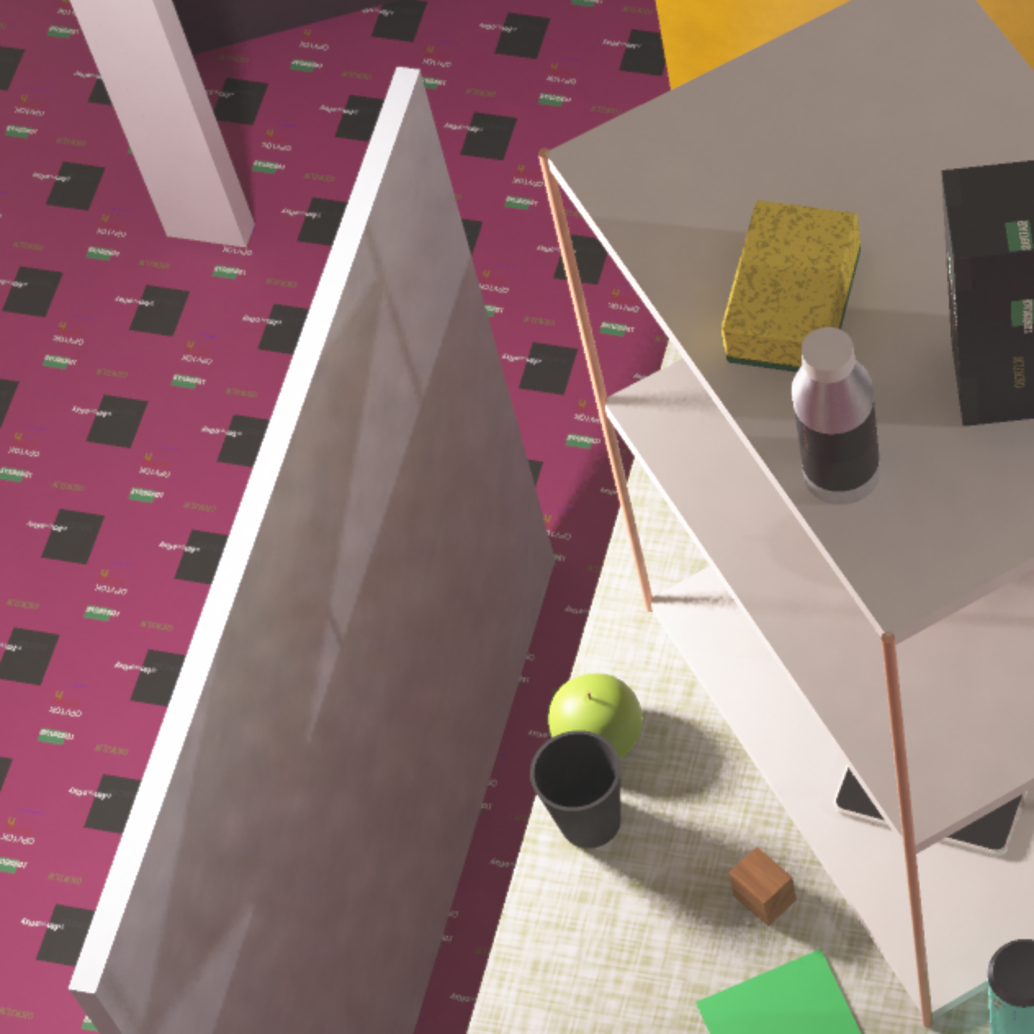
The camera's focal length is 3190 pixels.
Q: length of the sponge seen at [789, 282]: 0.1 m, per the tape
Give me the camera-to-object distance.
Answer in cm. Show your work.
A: Actual span ≈ 10.0 cm (your figure)
Edges: (771, 367), (811, 209)
Apparent span = sqrt((811 - 771)^2 + (367 - 209)^2) = 163 px
Depth = focal length * actual span / apparent span = 3190 * 10.0 / 163 = 195.7 cm
